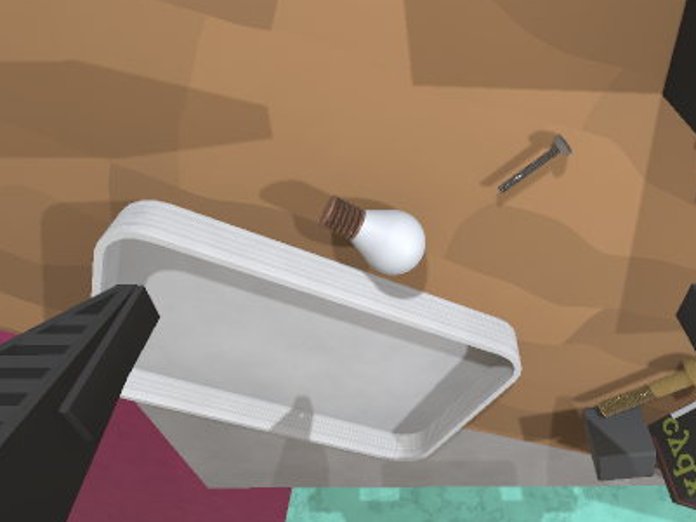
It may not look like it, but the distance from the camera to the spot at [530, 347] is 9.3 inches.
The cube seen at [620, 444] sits 9.7 inches from the camera.
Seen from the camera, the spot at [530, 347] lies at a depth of 9.3 inches.
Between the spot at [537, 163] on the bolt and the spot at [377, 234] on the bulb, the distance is 2.4 inches.
